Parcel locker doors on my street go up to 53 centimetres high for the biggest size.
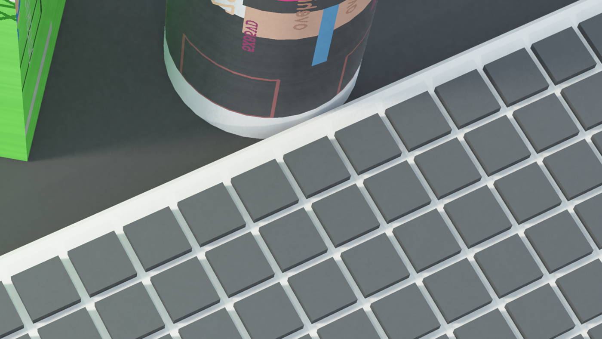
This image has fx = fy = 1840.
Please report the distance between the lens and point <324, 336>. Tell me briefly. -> About 56.1 centimetres.
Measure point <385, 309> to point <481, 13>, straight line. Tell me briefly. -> roughly 12.6 centimetres
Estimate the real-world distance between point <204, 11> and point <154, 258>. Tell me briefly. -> About 7.8 centimetres, straight-line.
